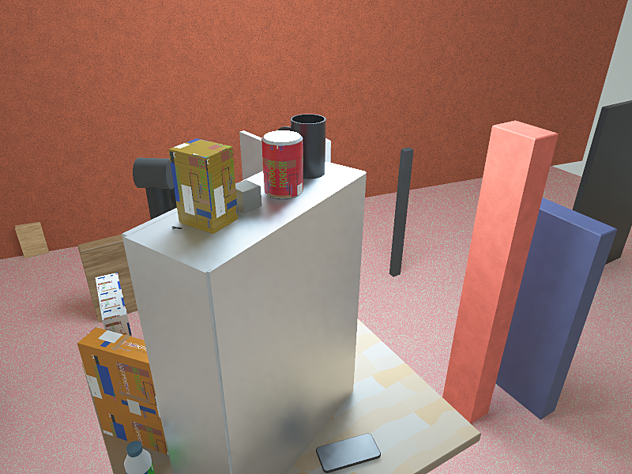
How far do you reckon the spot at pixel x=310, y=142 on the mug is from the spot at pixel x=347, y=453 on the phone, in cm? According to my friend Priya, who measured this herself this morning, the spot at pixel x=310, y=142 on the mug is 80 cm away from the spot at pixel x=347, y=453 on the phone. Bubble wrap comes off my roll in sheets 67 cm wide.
80 cm
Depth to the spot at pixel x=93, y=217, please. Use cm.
approx. 404.1 cm
